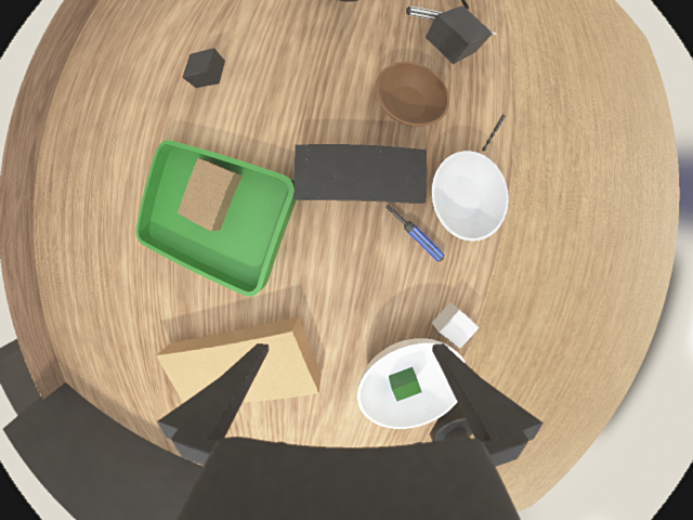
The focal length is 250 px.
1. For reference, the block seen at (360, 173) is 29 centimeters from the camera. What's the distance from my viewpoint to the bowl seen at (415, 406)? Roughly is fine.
~37 centimeters.
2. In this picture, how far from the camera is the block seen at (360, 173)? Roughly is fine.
29 centimeters.
